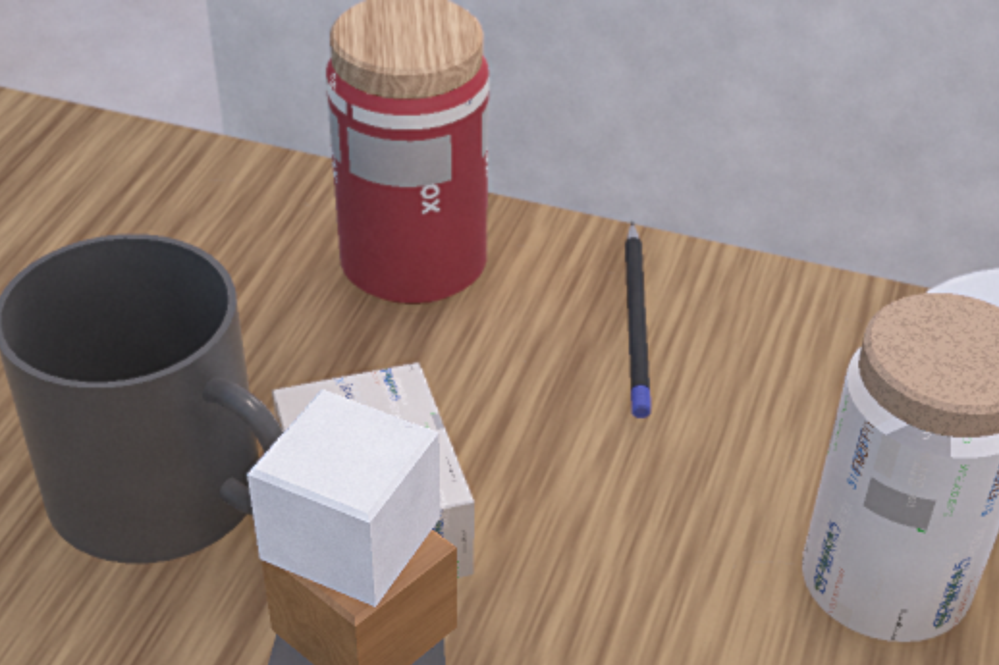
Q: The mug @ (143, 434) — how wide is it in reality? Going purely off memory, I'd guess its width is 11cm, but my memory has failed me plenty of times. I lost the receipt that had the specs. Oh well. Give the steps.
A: Distance from the camera ≈ 58.5 cm
Edge pixels: (24, 430), (246, 365)
Size in pixels = √((246 − 24)² + (430 − 365)²) = 231 px
Focal length ≈ 1520 px
True size = distance from the camera × size in pixels ÷ focal length = 58.5 × 231 ÷ 1520 = 8.9 cm
